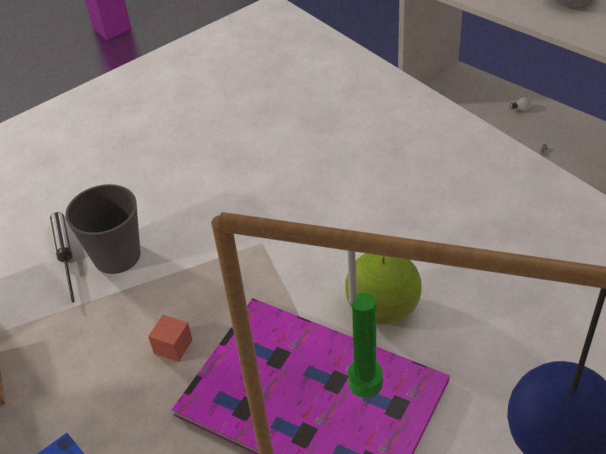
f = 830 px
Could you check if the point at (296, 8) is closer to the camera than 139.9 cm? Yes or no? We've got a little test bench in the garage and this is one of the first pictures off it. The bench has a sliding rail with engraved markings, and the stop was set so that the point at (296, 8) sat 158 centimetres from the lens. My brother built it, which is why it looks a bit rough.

No.

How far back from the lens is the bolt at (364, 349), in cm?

47.8 cm.

